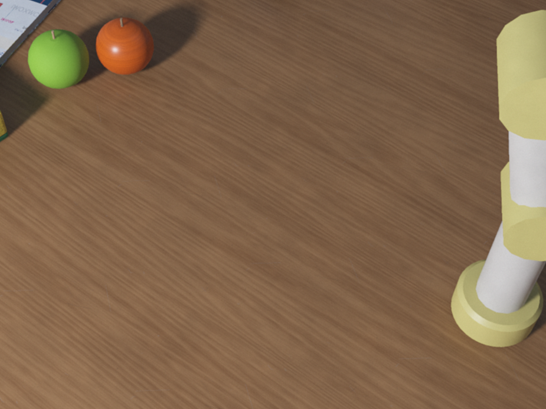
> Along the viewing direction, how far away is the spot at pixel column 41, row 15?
996 millimetres
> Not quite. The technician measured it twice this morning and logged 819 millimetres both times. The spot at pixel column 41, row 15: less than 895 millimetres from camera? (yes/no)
Yes
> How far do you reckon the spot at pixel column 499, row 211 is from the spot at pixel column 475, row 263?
79 millimetres
